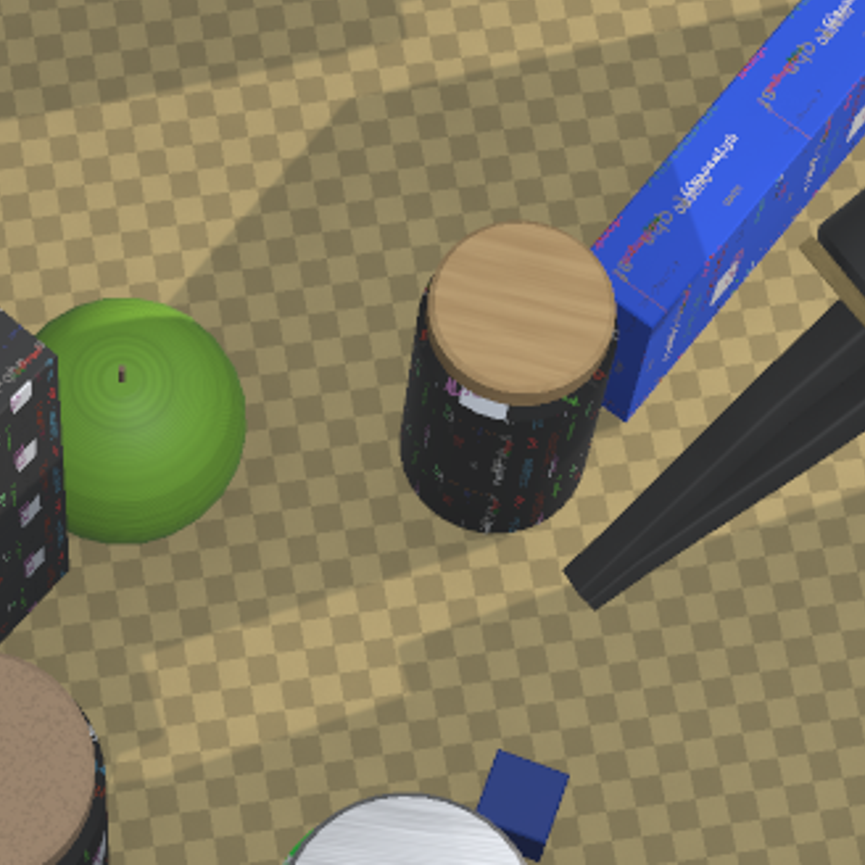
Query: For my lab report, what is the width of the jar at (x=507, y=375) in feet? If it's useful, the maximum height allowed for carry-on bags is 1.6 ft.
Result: 0.2 ft.
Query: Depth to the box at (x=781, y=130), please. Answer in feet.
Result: 4.7 ft.
